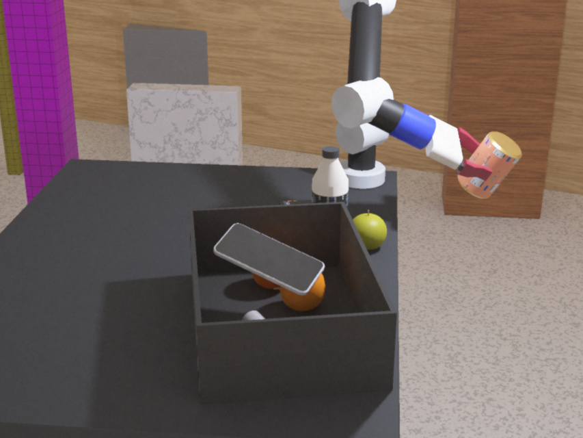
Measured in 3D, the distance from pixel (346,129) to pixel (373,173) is 11 cm.
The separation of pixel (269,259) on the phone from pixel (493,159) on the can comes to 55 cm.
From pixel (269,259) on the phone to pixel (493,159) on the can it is 55 cm.
